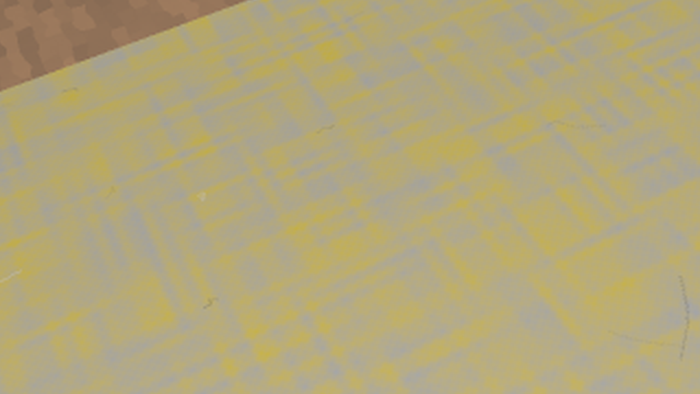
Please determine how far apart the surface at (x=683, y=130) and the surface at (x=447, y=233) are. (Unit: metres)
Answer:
Around 0.063 m, point to point.
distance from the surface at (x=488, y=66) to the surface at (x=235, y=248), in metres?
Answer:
It's about 0.083 m.
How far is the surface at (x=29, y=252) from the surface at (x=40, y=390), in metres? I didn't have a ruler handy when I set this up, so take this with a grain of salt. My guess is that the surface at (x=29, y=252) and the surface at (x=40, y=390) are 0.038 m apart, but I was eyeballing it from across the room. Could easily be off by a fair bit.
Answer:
My estimate is 0.041 m.
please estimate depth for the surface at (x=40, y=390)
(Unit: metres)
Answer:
It's roughly 0.232 m from the lens.
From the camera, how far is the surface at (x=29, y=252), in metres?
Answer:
That's 0.261 m.
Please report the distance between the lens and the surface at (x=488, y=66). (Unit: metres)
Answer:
It's 0.284 m away.
